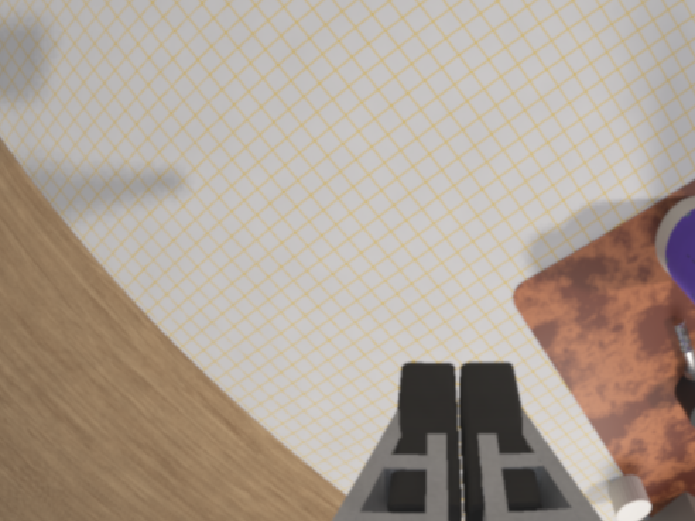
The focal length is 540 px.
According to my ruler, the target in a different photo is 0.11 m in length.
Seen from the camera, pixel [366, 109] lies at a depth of 0.269 m.
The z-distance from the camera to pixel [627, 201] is 0.269 m.
